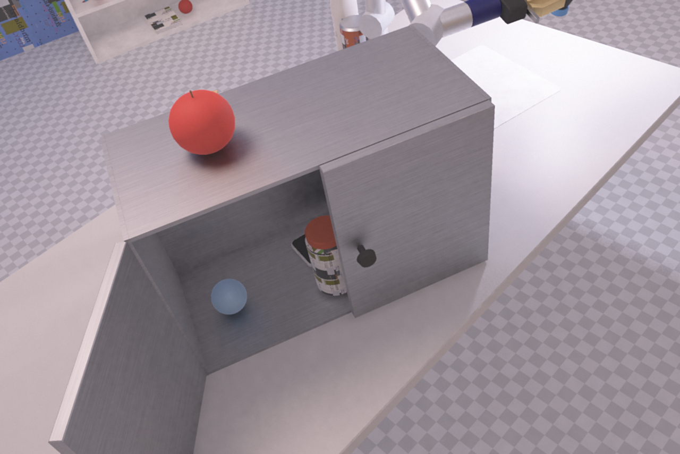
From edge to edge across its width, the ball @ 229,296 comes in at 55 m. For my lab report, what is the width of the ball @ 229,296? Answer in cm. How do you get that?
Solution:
55 m can't be right, so I'll go by the picture.
Depth ≈ 97.5 cm
Edges: (211, 296), (246, 296)
Size in the image = 246 − 211 = 35 px
Focal length ≈ 620 px
Physical size = depth × size in the image ÷ focal length = 97.5 × 35 ÷ 620 = 5.5 cm
